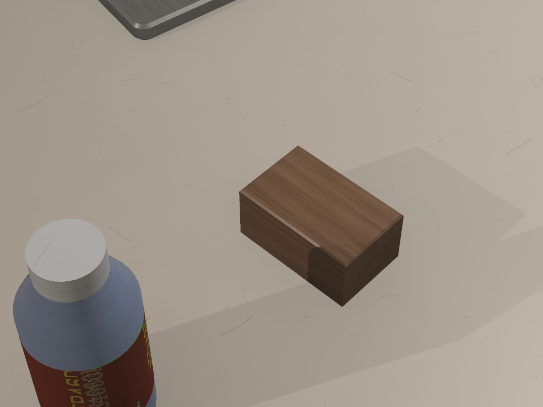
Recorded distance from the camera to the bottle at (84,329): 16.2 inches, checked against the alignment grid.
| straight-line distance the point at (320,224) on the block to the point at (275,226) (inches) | 0.9 |
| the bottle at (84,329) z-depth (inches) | 16.2 |
